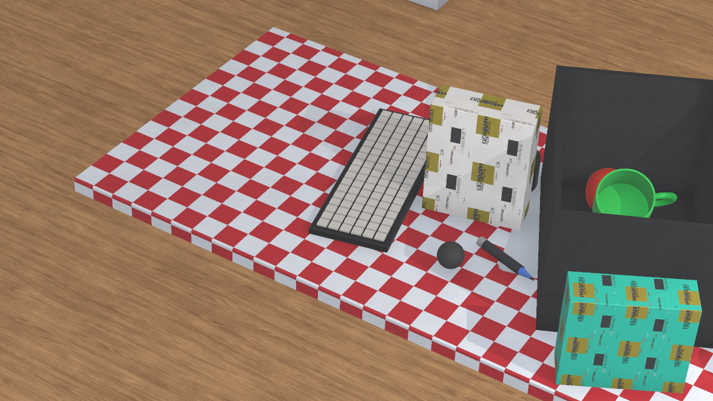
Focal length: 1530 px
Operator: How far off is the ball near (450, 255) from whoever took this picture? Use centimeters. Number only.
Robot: 232
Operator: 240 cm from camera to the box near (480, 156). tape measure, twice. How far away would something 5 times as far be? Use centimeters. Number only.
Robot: 1200
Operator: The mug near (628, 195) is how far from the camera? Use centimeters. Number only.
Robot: 244
